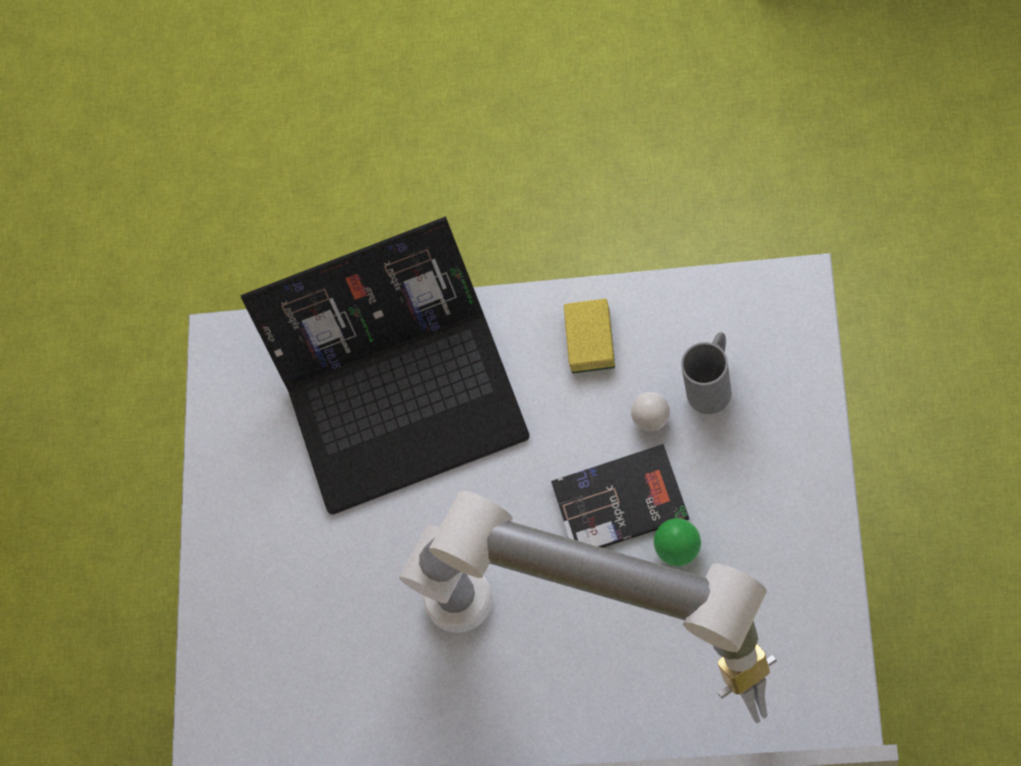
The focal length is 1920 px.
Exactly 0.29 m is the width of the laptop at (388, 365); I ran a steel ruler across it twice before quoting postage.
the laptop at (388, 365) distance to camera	2.64 m
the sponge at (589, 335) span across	0.06 m
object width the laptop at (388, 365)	0.29 m
